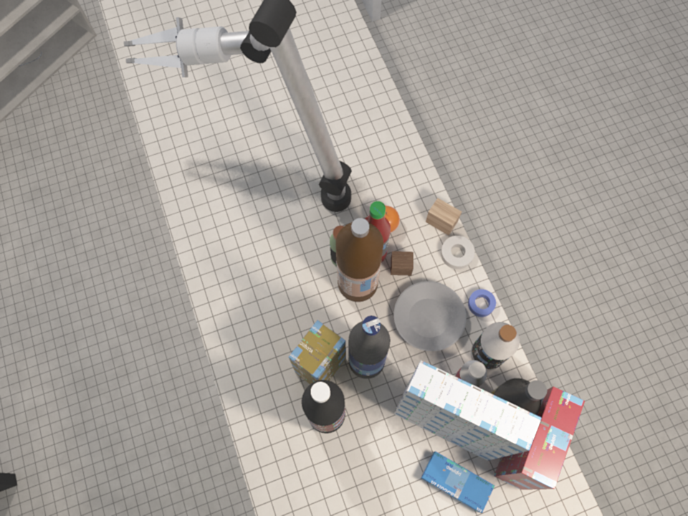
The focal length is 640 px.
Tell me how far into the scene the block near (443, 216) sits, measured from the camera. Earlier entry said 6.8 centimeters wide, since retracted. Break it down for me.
Real span ≈ 6.5 cm
Edge pixels: (430, 209), (456, 224)
Apparent span = √((456 - 430)² + (224 - 209)²) = 30 px
Depth = focal length · real span / apparent span = 640 · 6.5 / 30 = 138.7 cm
